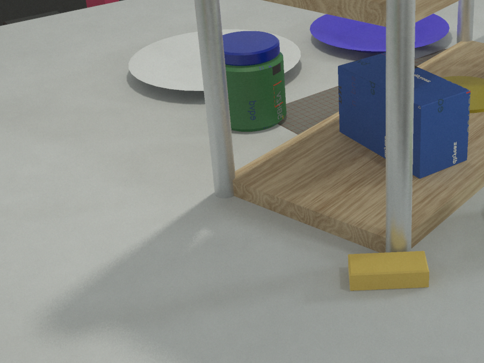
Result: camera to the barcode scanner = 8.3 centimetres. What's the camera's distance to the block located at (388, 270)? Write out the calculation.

Physical size: about 3.1 cm
Edge pixels: (387, 252), (389, 288)
Size in the image = sqrt((389 - 387)^2 + (288 - 252)^2) = 36 px
Focal length: about 840 px
Depth = focal length * physical size / size in the image = 840 * 3.1 / 36 = 72.3 cm
